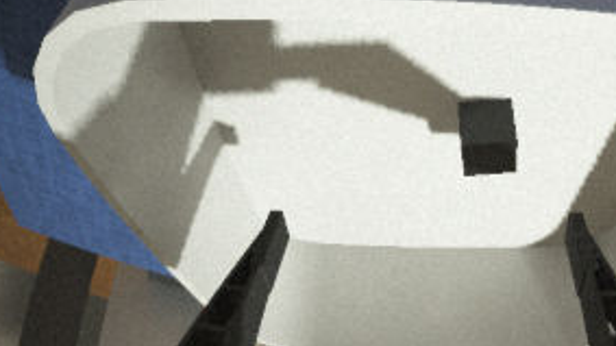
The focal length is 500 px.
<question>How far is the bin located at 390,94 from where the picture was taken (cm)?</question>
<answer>roughly 16.9 cm</answer>
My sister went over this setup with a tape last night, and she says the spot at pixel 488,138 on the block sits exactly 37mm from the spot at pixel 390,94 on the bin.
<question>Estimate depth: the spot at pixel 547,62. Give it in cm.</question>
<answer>roughly 14.4 cm</answer>
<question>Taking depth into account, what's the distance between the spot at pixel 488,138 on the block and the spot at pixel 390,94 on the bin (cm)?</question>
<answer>3.7 cm</answer>
